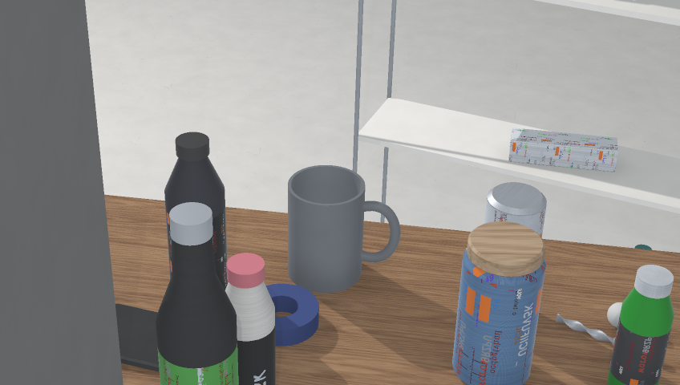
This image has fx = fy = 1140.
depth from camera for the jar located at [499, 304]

About 93.5 cm.

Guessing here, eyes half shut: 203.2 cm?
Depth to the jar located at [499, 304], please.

About 93.5 cm.

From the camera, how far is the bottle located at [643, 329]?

About 94.8 cm.

